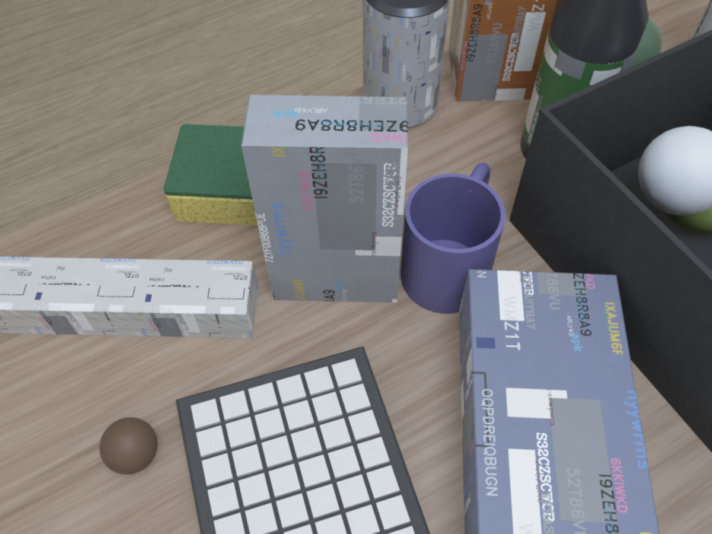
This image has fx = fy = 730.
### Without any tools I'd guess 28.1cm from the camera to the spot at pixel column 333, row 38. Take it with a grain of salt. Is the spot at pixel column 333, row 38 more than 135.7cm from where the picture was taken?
Yep

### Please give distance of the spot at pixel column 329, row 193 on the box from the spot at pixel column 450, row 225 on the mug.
14.3cm

